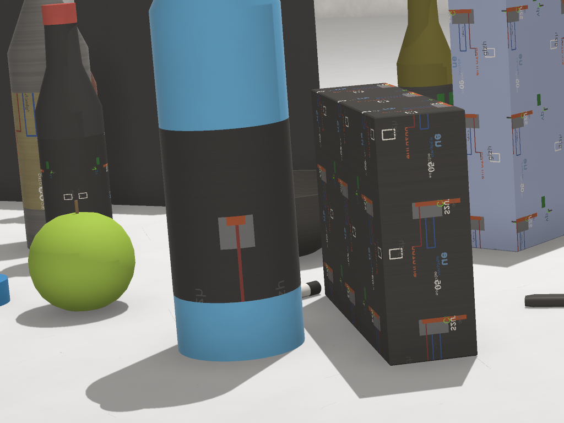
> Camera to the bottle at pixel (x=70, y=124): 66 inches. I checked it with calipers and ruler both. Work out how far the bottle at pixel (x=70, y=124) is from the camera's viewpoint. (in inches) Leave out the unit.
66
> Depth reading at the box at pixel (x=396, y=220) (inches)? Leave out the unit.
47.5
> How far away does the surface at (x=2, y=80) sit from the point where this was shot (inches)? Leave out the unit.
85.3
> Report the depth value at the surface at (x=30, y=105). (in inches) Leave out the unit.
70
